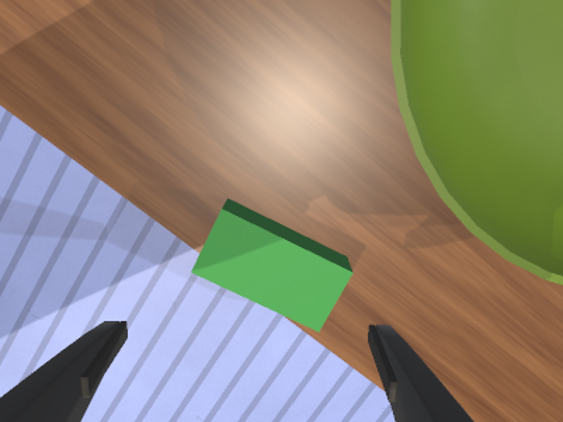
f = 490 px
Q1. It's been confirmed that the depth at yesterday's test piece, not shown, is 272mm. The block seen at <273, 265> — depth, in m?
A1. Looks like 0.194m.

